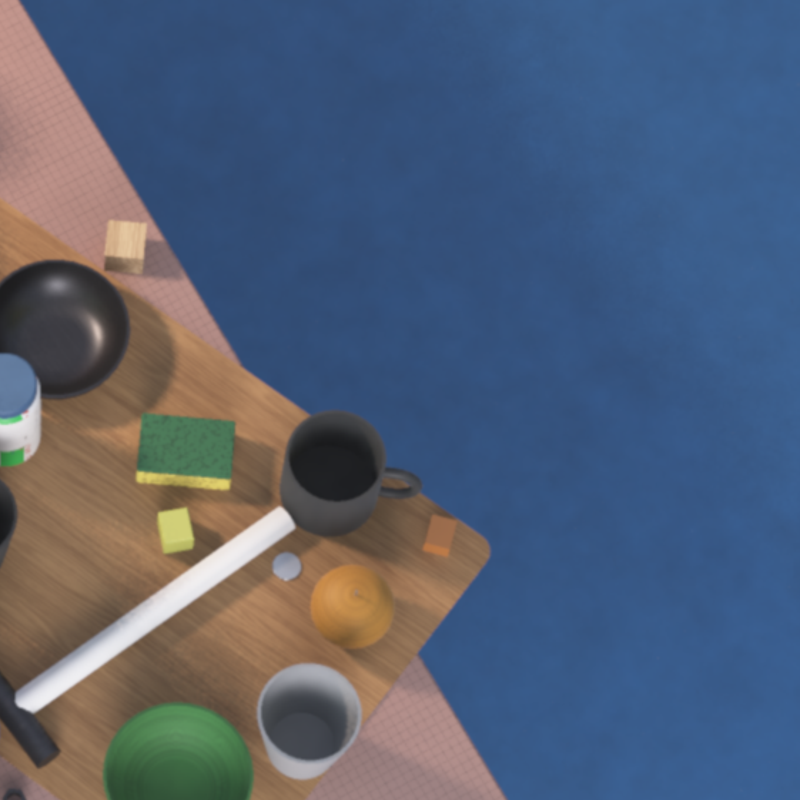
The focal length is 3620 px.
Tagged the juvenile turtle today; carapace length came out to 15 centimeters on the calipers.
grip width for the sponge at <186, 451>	9 centimeters.
